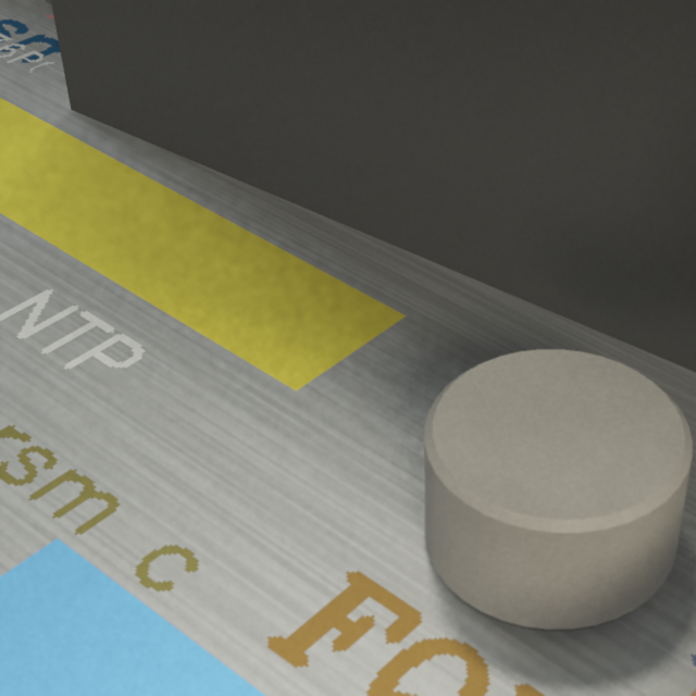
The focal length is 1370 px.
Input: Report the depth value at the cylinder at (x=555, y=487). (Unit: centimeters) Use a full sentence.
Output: In camera coordinates, the cylinder at (x=555, y=487) has a depth of 20.5 cm.
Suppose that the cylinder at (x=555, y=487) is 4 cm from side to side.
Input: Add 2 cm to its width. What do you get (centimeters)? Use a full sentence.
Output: That comes to 6 cm.
